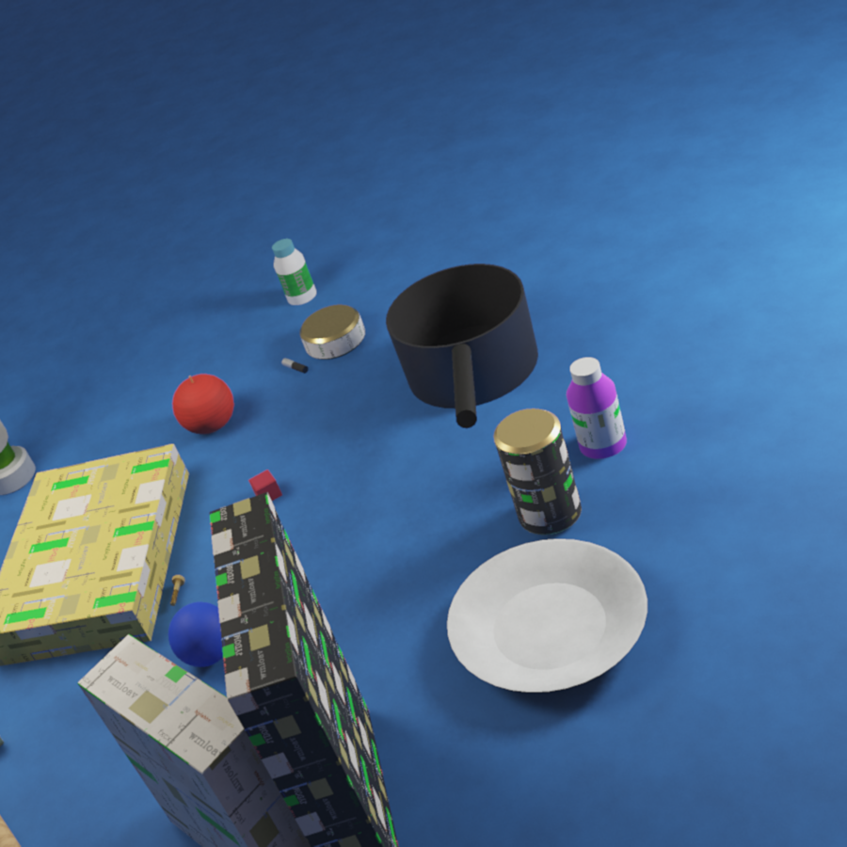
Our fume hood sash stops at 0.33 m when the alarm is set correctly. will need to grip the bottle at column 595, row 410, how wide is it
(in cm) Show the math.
Distance from the camera ≈ 127.8 cm
Edges: (571, 413), (617, 402)
Apparent span = √((617 - 571)² + (413 - 402)²) = 47 px
Focal length ≈ 1210 px
Physical span = distance from the camera × apparent span / focal length = 127.8 × 47 / 1210 = 5.0 cm
